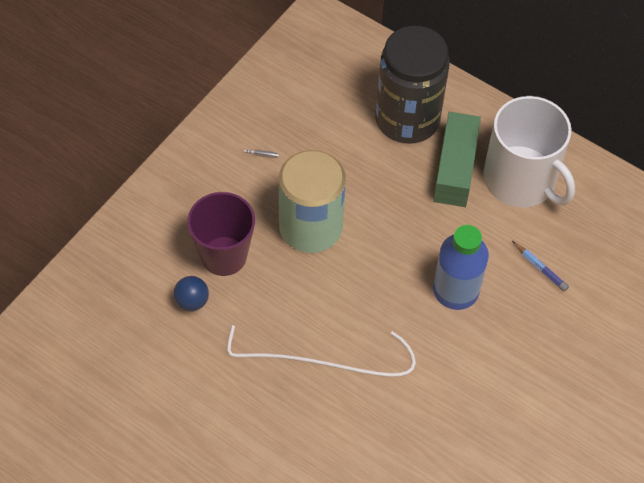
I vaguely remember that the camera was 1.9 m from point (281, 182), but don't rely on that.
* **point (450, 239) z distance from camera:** 1.5 m.
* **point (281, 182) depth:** 1.52 m.
